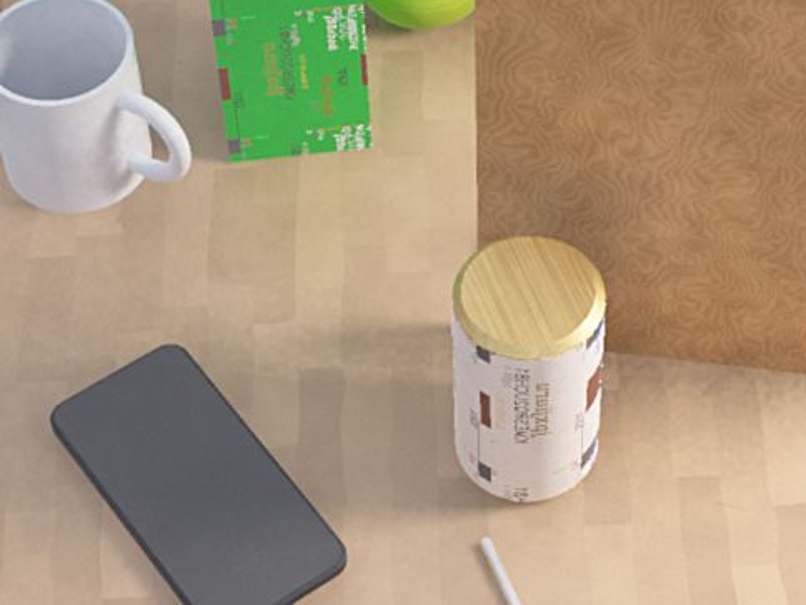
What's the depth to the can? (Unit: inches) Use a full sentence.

The range from the camera to the can is 42 in.

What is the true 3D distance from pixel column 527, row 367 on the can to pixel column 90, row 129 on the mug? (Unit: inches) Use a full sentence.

From pixel column 527, row 367 on the can to pixel column 90, row 129 on the mug it is 10.9 in.

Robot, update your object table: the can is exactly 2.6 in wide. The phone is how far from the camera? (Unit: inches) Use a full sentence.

Relative to the camera, the phone sits at a depth of 46.8 in.

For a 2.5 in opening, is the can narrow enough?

no

